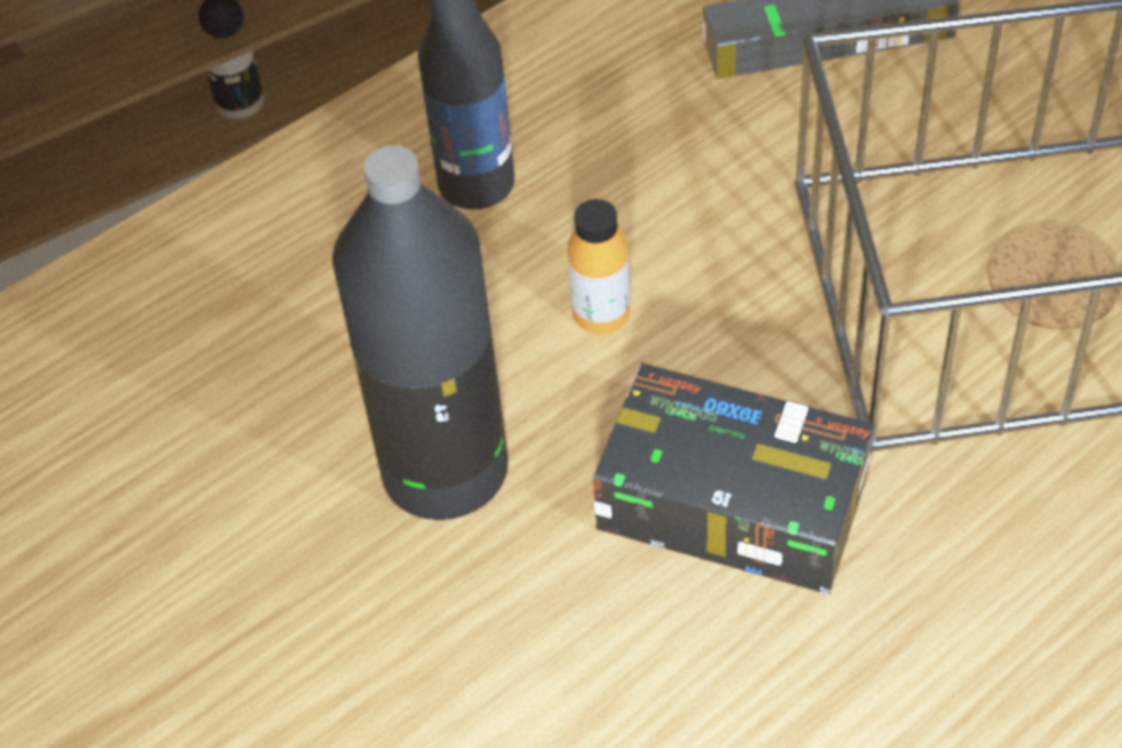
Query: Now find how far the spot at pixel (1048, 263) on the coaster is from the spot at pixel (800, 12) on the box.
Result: about 292 millimetres
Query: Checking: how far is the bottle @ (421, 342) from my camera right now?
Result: about 1177 millimetres
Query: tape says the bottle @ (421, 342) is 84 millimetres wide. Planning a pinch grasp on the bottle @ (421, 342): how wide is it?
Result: 84 millimetres
